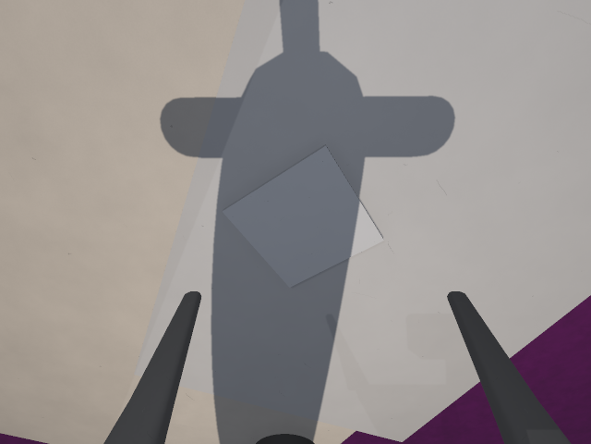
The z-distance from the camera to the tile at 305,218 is 23.3 cm.
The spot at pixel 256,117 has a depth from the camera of 19.9 cm.
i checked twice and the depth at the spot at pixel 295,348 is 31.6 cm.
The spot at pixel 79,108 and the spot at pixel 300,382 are 33.2 cm apart.
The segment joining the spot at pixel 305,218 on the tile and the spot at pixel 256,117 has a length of 8.1 cm.
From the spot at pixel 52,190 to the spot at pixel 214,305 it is 15.9 cm.
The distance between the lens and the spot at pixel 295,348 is 31.6 cm.
